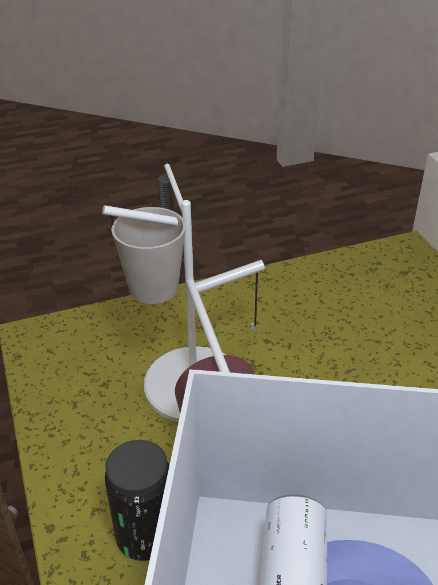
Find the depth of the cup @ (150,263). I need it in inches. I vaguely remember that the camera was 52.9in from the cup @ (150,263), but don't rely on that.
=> 31.2
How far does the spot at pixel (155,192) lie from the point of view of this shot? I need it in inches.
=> 124.1
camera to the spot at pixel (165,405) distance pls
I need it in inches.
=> 38.2
